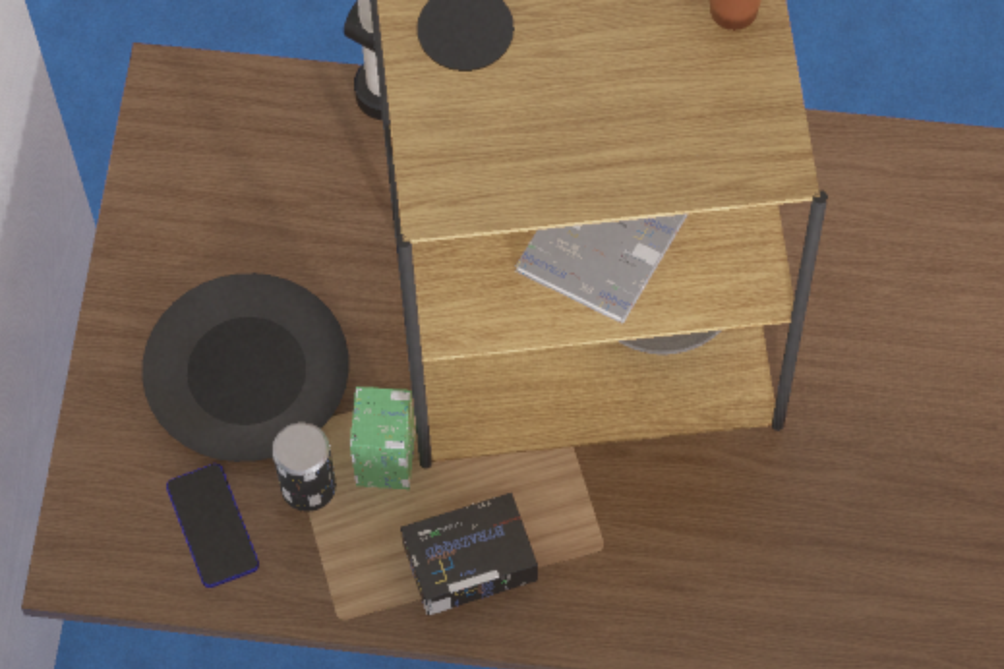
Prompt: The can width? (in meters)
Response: ~0.06 m.

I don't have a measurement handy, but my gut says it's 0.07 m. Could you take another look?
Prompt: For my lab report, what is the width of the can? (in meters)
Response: ~0.06 m.

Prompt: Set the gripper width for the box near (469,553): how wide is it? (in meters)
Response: ~0.14 m.

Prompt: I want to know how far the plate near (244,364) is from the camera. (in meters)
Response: ~3.48 m.

